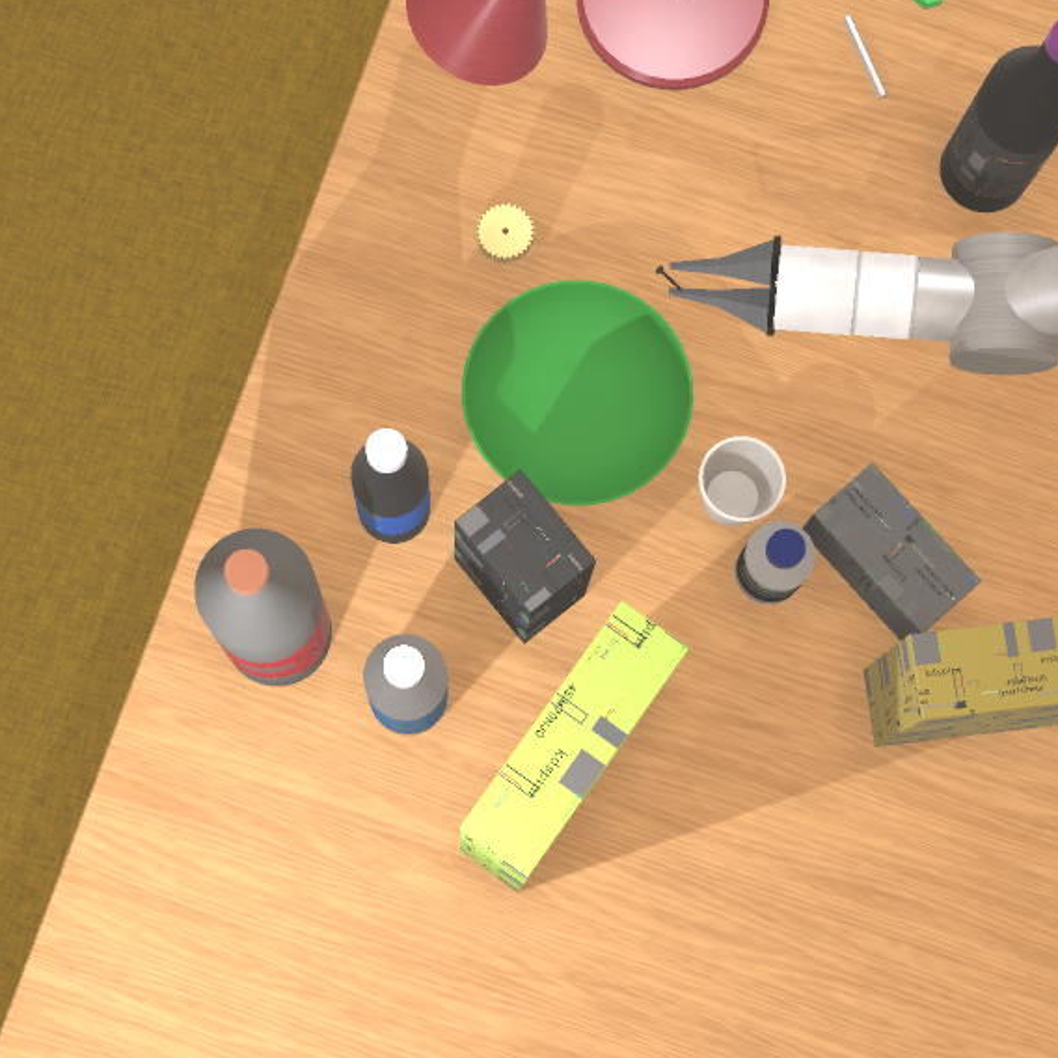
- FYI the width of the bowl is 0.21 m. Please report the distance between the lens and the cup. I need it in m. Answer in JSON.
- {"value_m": 2.28}
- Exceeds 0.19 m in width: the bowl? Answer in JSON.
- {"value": true}
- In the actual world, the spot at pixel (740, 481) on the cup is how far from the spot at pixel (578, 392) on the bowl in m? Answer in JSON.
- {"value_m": 0.17}
